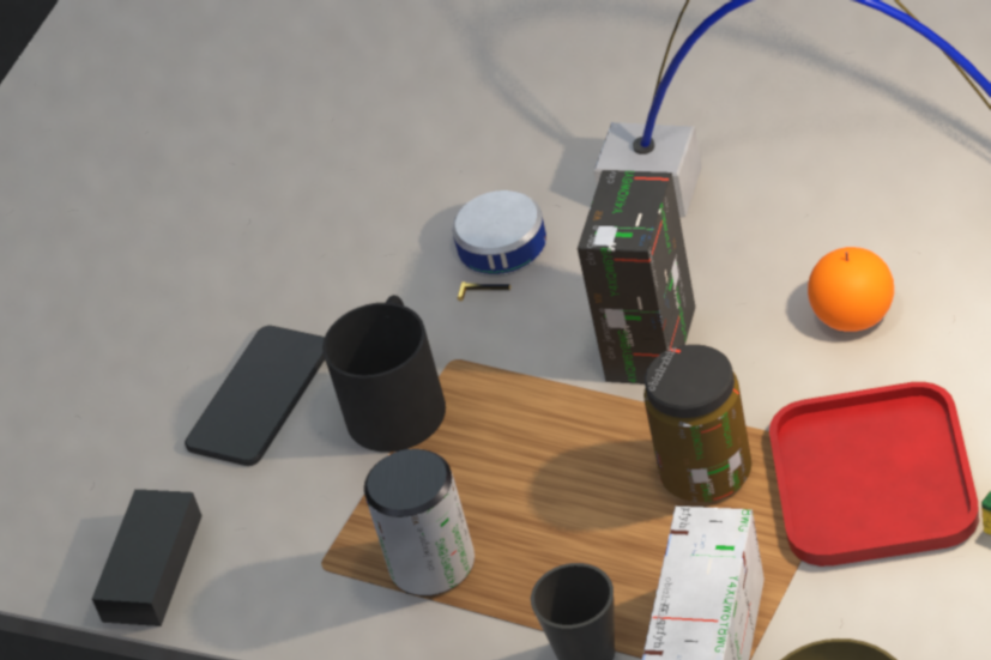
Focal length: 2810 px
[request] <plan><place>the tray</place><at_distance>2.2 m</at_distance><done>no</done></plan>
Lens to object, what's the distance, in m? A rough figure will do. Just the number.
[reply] 2.3
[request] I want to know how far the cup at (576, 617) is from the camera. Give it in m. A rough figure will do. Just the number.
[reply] 2.3
